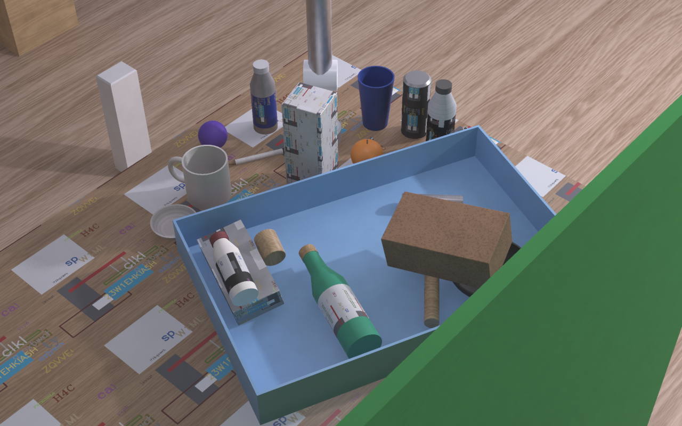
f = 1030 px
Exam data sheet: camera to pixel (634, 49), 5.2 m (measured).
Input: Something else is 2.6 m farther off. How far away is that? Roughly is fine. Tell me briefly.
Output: It works out to 7.8 m.
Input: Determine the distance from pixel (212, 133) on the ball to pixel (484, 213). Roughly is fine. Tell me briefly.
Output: I get 0.8 m.
